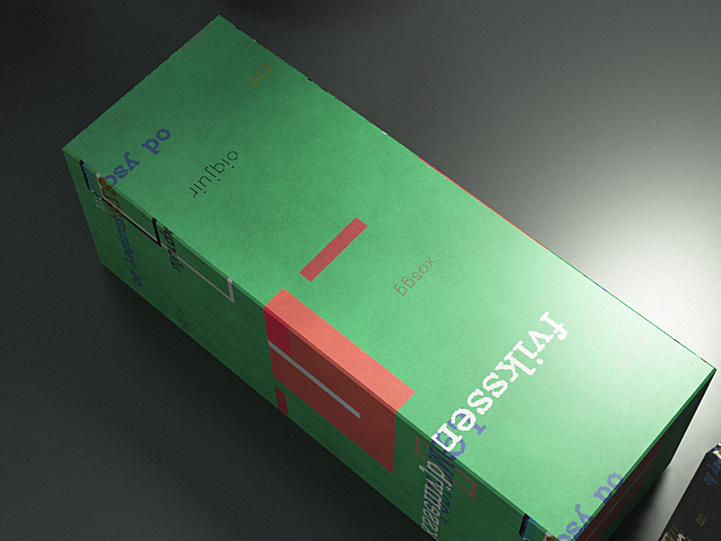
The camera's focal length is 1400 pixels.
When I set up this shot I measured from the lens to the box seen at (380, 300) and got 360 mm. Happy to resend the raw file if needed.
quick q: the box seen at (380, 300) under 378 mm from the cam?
Yep.

